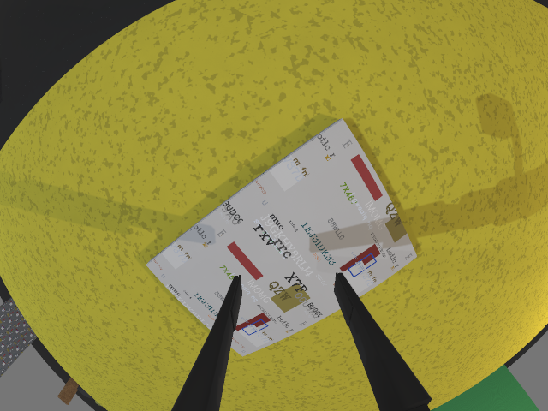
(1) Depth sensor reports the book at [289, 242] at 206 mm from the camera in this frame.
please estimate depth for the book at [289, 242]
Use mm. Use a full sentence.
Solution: The z-distance from the camera to the book at [289, 242] is 206 mm.
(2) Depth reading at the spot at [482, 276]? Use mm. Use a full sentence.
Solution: The camera is separated from the spot at [482, 276] by 235 mm.
